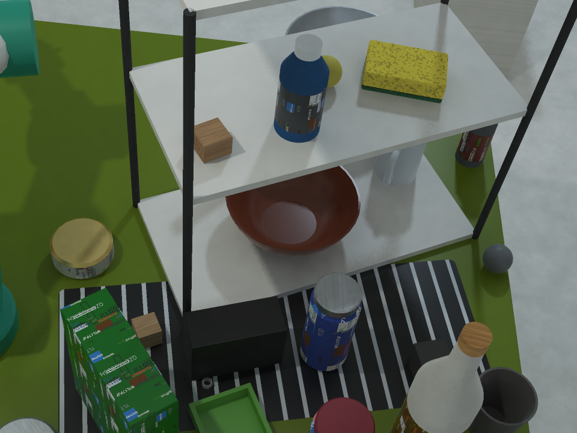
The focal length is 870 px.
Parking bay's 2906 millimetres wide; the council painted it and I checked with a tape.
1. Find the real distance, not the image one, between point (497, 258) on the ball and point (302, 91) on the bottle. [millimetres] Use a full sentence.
Going straight from point (497, 258) on the ball to point (302, 91) on the bottle covers 445 millimetres.
